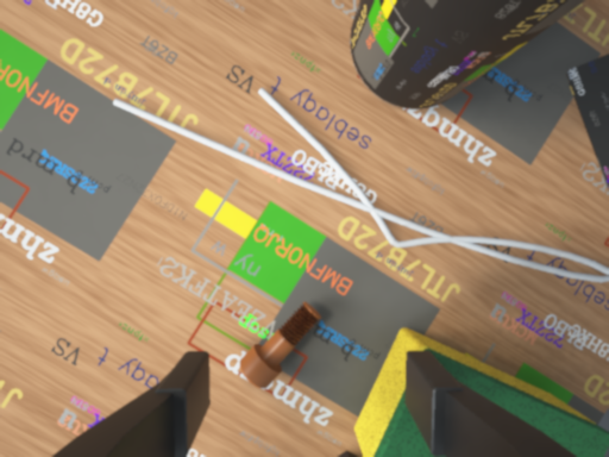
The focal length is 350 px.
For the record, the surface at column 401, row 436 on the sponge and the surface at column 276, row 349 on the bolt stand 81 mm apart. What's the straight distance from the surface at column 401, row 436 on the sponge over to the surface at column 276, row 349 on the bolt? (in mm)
81 mm
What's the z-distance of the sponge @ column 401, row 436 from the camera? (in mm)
184 mm
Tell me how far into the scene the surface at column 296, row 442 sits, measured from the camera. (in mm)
226 mm
